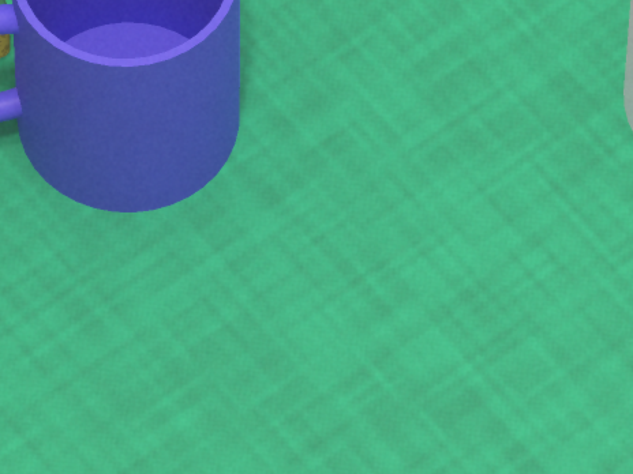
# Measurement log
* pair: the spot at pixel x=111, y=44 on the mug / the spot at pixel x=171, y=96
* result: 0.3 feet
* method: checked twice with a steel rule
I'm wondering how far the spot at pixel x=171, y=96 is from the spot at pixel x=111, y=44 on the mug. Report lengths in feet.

0.3

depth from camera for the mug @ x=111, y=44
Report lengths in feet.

9.4

